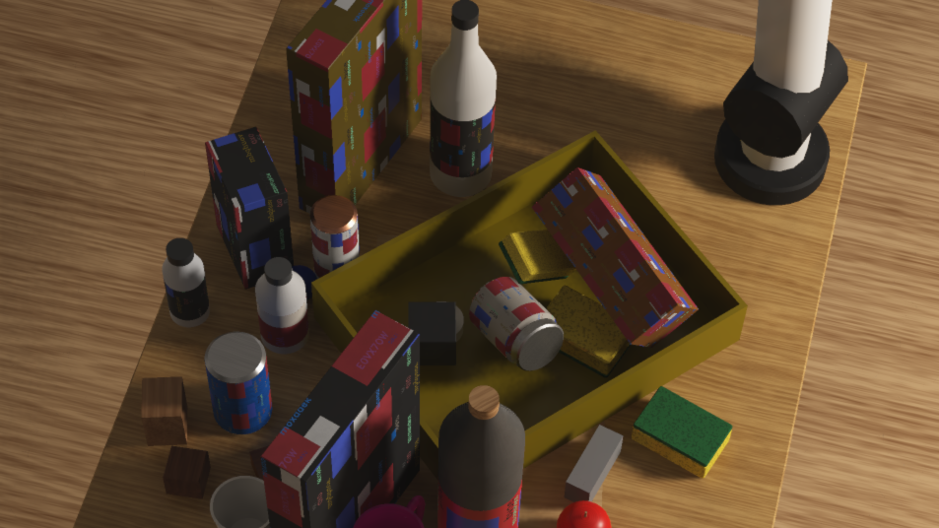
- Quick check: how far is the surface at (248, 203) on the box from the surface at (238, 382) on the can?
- That's roughly 0.21 m.
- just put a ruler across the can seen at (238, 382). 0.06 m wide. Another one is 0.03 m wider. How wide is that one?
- That comes to 0.09 m.
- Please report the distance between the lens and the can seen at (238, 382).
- The camera is 2.17 m from the can seen at (238, 382).
